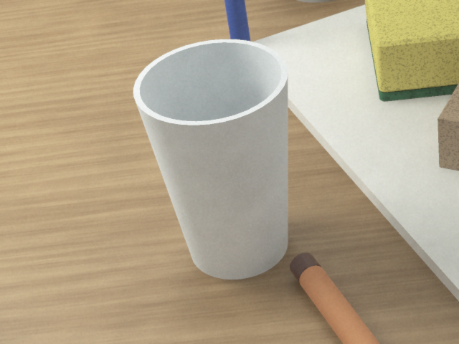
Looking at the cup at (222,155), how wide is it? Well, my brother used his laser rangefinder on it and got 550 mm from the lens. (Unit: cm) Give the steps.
Depth ≈ 55.0 cm, as given
Opposite edges: (156, 159), (287, 159)
Size in the image = 287 − 156 = 131 px
Focal length ≈ 1130 px
Physical size = depth × size in the image / focal length = 55.0 × 131 / 1130 = 6.4 cm
